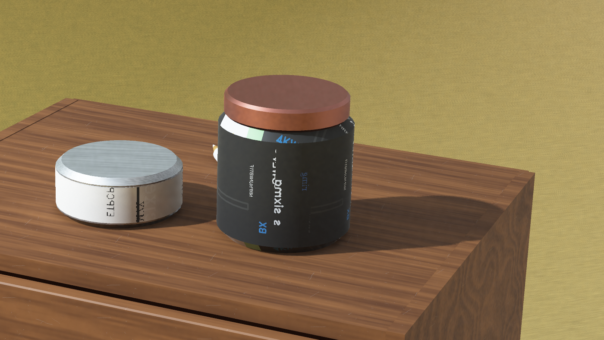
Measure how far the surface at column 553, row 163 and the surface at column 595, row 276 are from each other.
0.475 m
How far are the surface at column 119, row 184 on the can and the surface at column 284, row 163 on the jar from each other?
0.116 m
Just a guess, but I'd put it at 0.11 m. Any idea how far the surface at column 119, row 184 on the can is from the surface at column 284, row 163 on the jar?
0.116 m
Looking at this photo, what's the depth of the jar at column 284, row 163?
0.969 m
